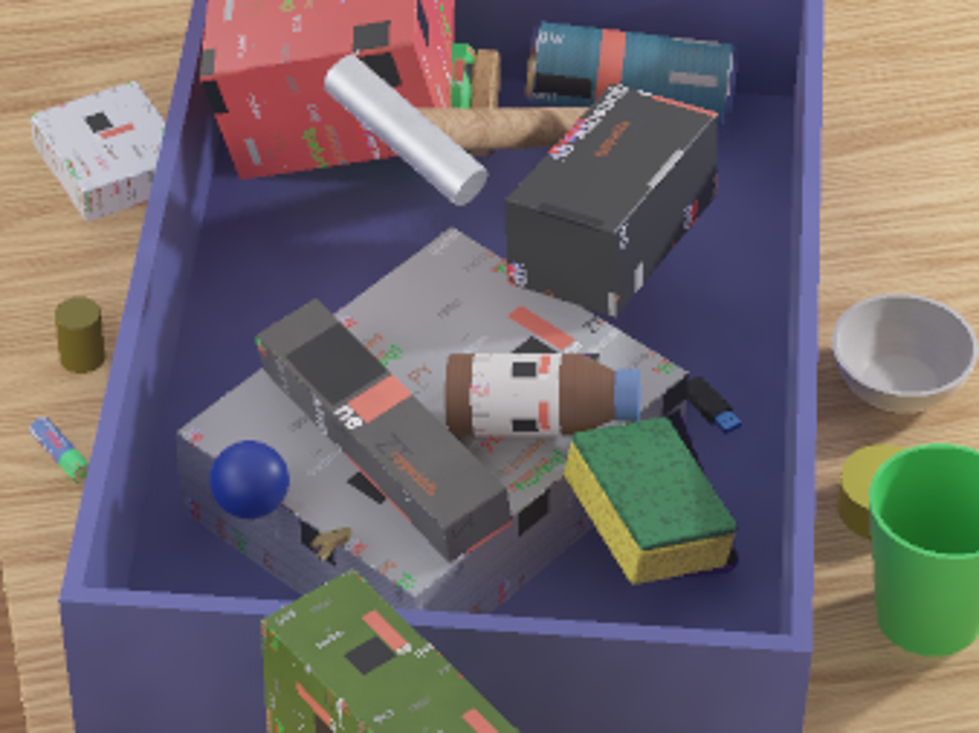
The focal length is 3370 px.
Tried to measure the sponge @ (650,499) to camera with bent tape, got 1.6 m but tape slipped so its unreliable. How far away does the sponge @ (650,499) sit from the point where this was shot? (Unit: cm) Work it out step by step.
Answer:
Actual size ≈ 9.8 cm
Edge pixels: (606, 428), (695, 571)
Size in the image = sqrt((695 - 606)^2 + (571 - 428)^2) = 168 px
Depth = focal length * actual size / size in the image = 3370 * 9.8 / 168 = 196.6 cm
